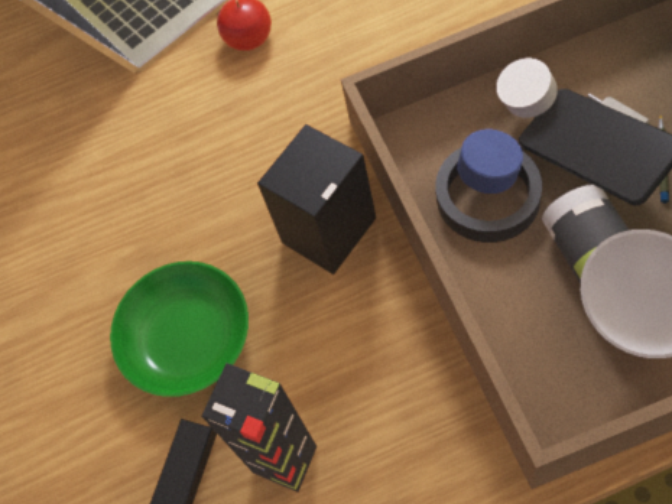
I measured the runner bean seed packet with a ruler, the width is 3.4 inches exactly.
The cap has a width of 1.9 inches.
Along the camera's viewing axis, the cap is 34.4 inches out.
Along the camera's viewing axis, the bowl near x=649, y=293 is 29.2 inches out.
